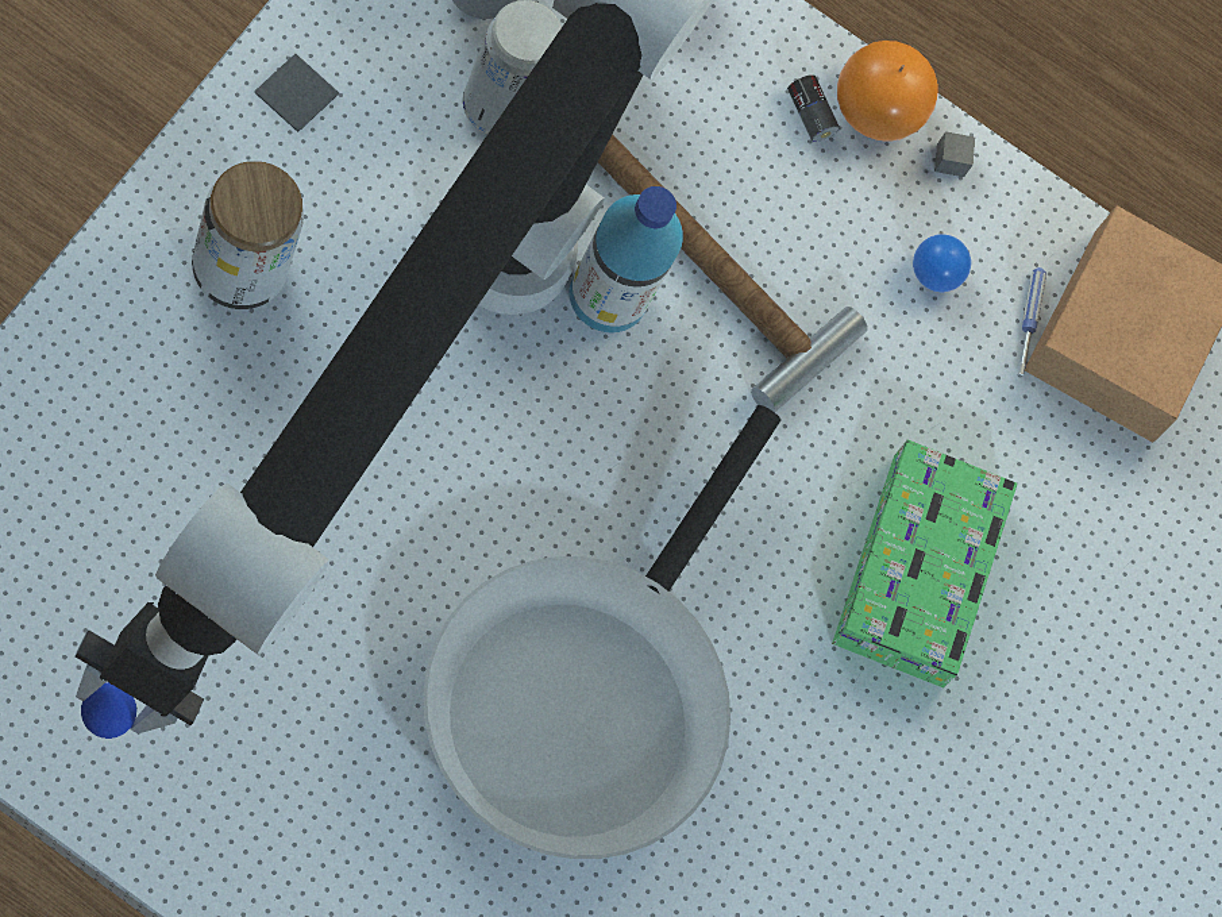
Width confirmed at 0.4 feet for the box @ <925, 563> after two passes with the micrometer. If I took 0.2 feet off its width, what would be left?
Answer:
0.2 feet
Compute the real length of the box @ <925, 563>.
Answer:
Roughly 0.7 feet
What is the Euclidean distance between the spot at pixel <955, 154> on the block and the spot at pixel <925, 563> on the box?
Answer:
Roughly 1.5 feet
